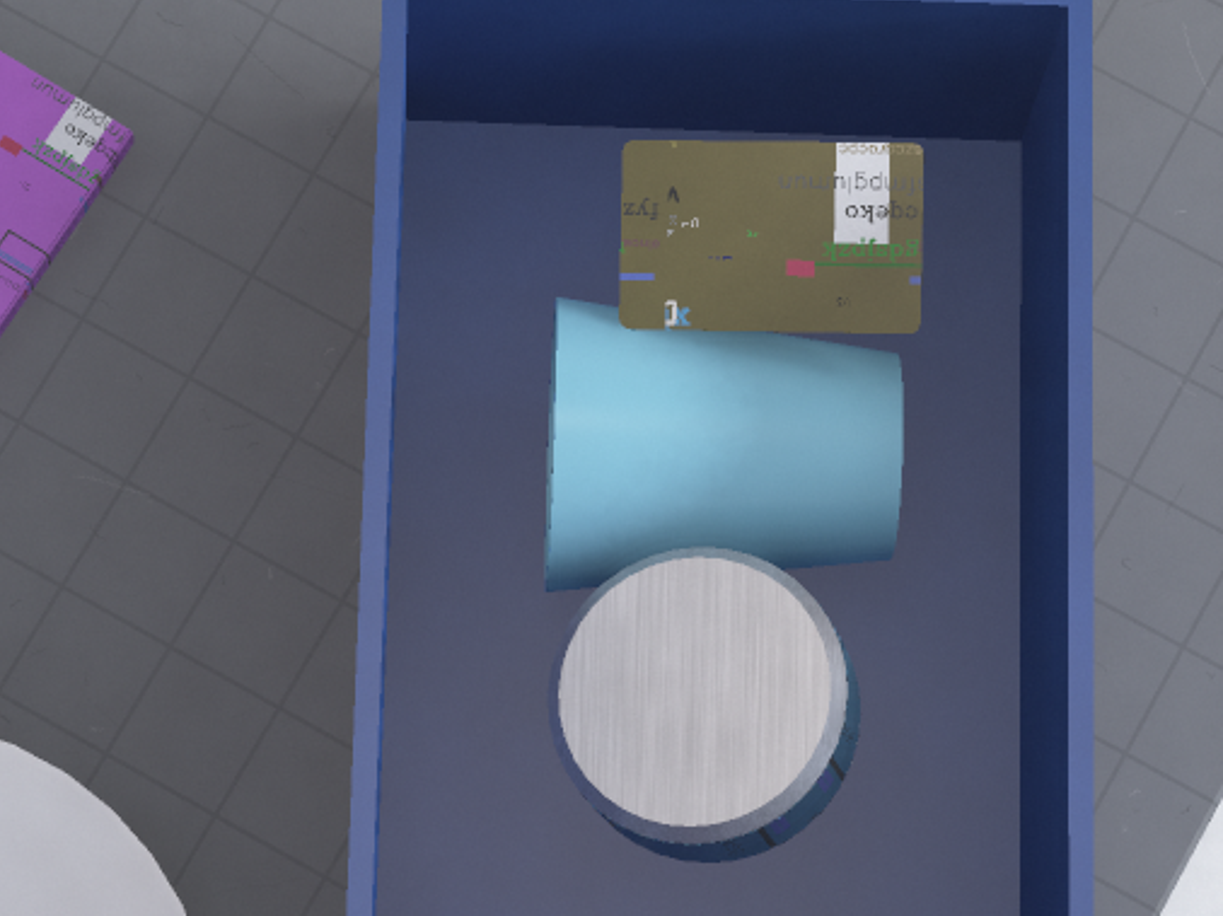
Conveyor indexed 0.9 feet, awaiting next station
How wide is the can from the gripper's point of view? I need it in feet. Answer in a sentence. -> The true width of the can is 0.3 feet.
